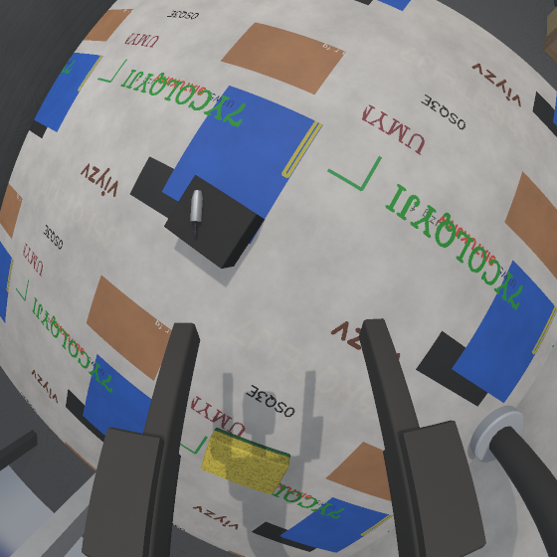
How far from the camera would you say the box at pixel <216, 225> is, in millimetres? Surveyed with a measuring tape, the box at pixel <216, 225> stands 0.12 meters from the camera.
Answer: 120 mm
